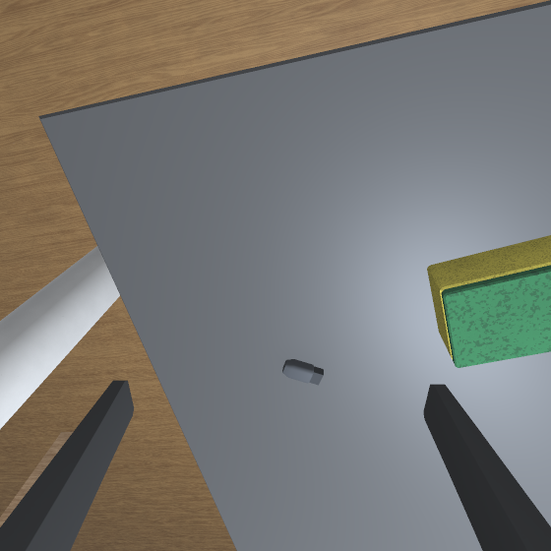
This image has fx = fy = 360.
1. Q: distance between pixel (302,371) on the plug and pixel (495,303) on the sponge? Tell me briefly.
Just about 14.8 centimeters.
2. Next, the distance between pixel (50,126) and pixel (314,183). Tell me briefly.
17.2 centimeters or so.
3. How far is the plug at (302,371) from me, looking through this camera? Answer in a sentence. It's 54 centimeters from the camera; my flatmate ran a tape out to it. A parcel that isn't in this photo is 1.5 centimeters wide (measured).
That's 54 centimeters.
